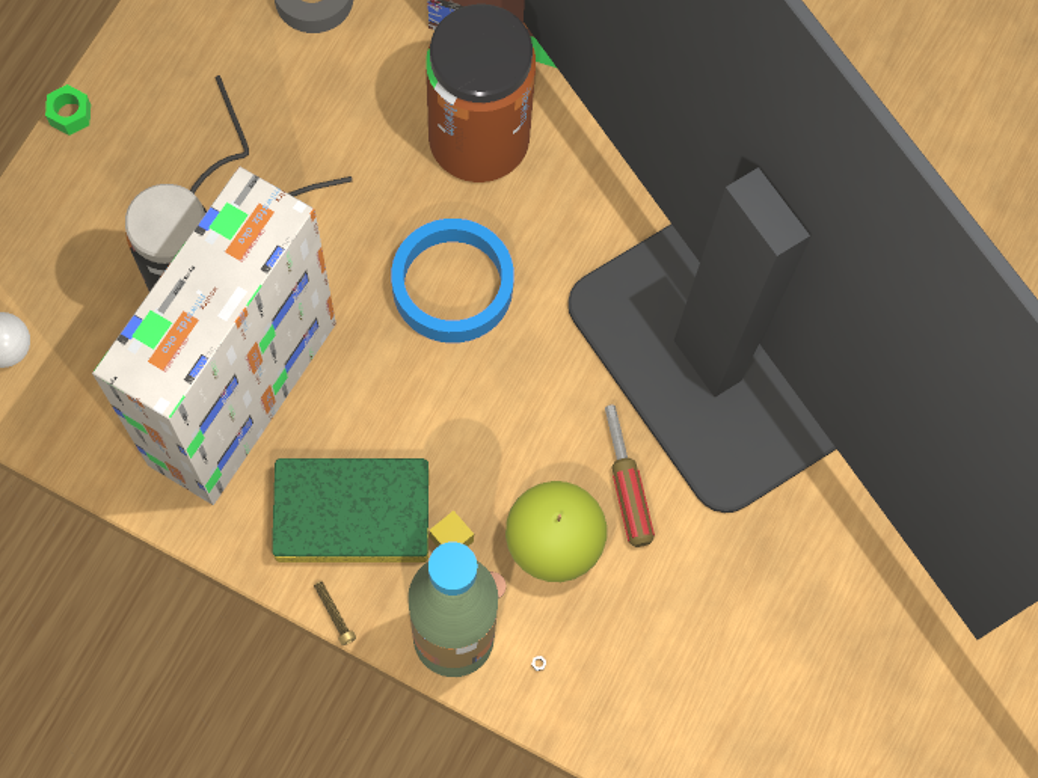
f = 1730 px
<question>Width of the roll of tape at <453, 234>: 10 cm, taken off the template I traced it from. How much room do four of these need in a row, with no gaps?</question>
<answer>It works out to 40 cm.</answer>
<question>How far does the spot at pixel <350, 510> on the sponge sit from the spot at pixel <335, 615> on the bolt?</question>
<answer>It comes to 8 cm.</answer>
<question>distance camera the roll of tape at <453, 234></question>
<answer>That's 144 cm.</answer>
